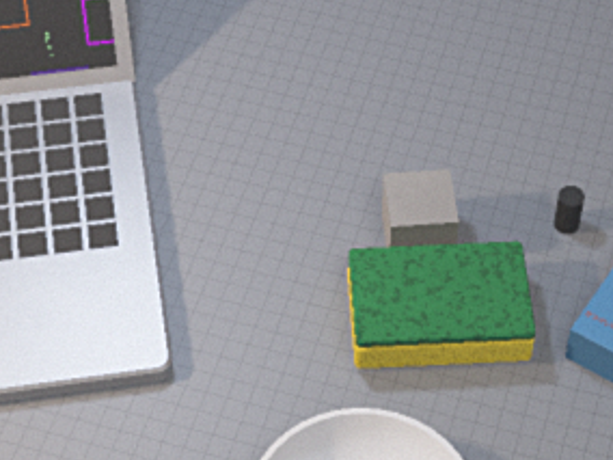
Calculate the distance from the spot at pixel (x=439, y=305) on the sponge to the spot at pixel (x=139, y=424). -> 0.166 metres
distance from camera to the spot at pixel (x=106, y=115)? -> 1.062 metres
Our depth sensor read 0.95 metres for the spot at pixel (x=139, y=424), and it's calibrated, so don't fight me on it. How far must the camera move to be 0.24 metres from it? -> 0.71 metres
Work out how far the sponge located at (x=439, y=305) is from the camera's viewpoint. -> 0.961 metres
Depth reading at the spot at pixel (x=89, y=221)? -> 1.014 metres
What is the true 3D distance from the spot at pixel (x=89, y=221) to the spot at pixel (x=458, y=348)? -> 0.215 metres
